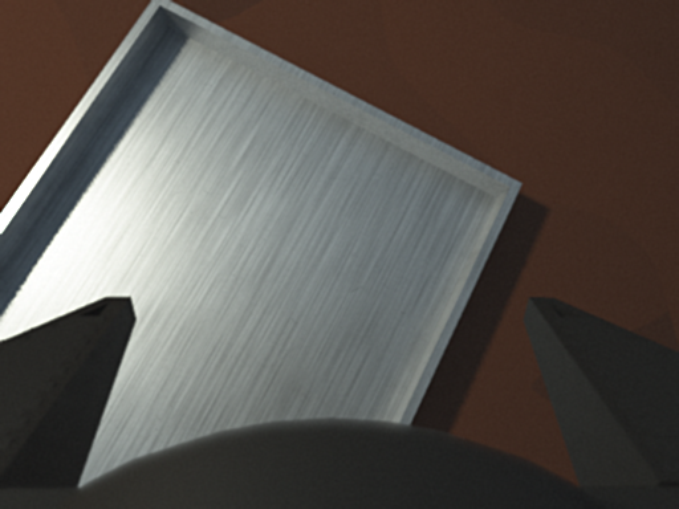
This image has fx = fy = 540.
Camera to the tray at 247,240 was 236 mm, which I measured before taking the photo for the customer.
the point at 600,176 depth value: 259 mm
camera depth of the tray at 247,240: 236 mm
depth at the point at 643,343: 104 mm
